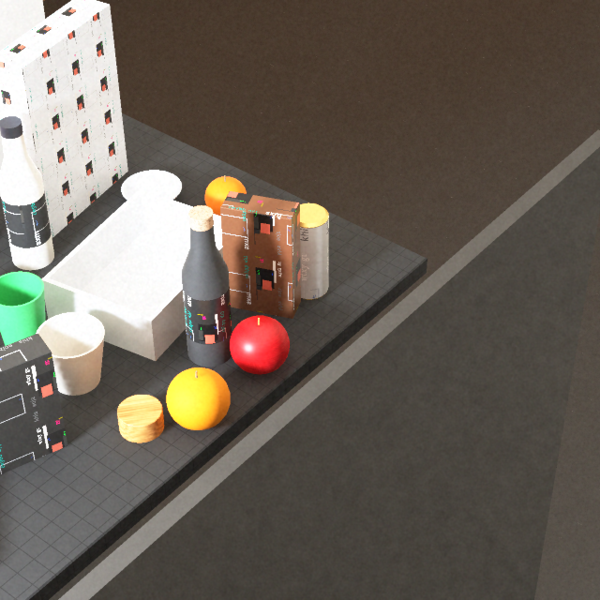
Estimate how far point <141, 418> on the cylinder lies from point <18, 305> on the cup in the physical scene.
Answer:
0.25 m.
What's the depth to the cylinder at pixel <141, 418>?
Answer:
1.68 m.
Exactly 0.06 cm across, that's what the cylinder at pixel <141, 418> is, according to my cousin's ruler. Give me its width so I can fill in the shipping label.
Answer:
That 0.06 cm doesn't fit this picture. I'd estimate 0.06 m.
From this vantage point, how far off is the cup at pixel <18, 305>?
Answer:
1.79 m.
